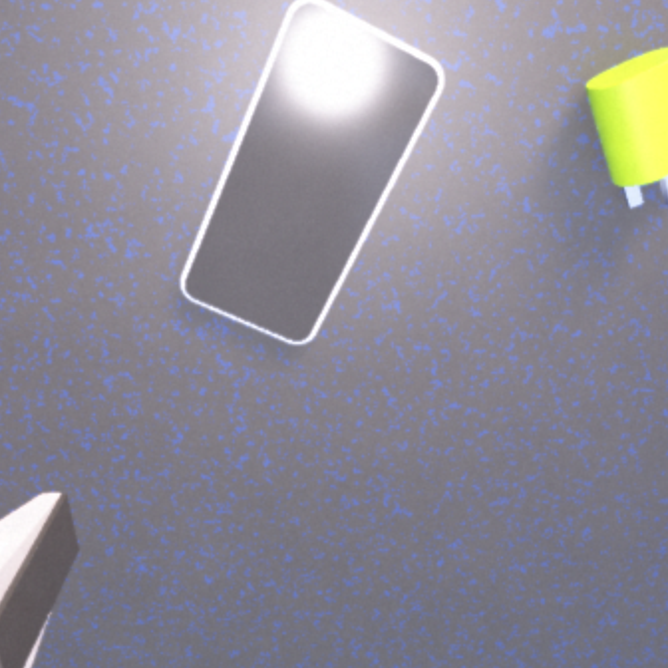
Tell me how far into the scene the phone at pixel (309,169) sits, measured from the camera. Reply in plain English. The camera is 32.4 cm from the phone at pixel (309,169).
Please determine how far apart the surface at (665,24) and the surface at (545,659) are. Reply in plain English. ~40.9 cm
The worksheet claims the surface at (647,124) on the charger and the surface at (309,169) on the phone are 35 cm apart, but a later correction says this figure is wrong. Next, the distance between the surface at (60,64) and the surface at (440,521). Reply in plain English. 33.1 cm
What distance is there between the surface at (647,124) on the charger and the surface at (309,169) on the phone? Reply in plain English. Close to 15 cm.
